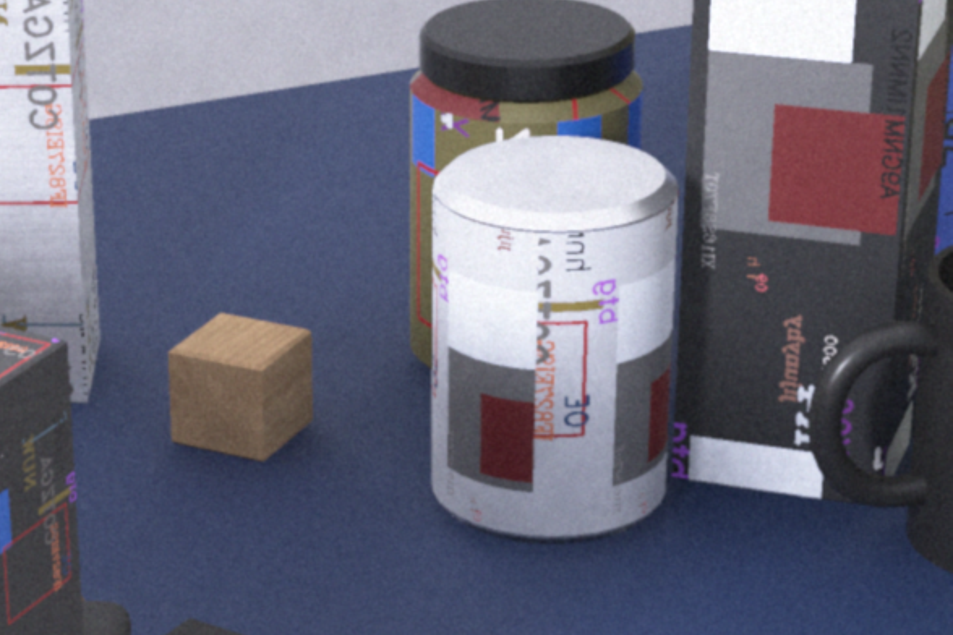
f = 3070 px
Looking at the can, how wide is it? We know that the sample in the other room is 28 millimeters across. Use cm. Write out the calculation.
Distance ~ 94.2 cm
Endpoints: (434, 339), (670, 340)
Apparent size = sqrt((670 - 434)**2 + (340 - 339)**2) = 236 px
Actual size = distance * apparent size / focal length = 94.2 * 236 / 3070 = 7.2 cm
